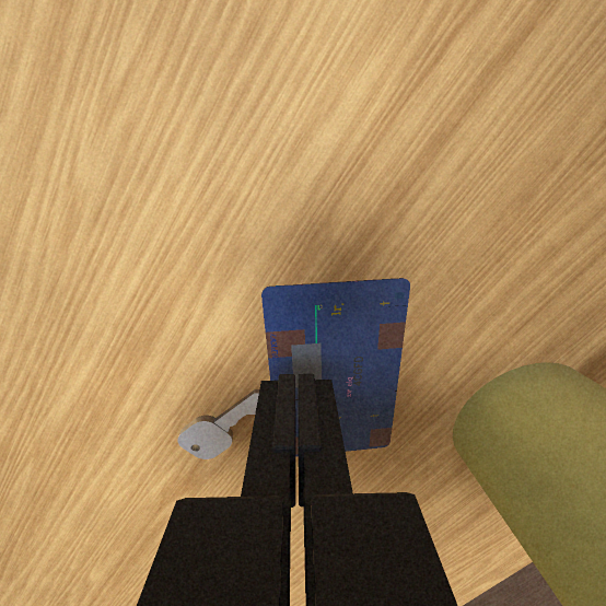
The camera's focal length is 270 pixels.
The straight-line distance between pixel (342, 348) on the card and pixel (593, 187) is 10 centimeters.
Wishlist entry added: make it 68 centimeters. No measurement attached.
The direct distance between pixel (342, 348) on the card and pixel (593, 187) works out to 10 centimeters.
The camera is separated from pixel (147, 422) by 11 centimeters.
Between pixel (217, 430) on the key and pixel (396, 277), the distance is 10 centimeters.
